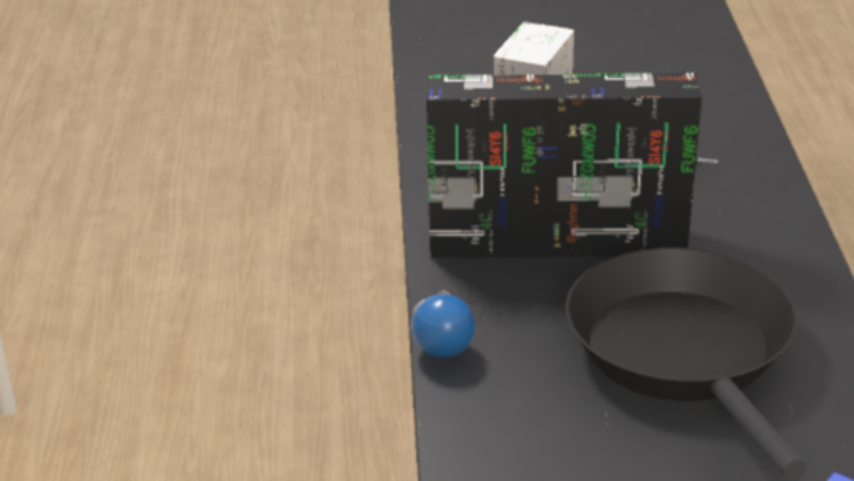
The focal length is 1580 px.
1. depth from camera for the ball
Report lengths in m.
1.62
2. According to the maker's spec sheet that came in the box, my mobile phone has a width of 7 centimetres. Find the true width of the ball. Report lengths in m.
0.06
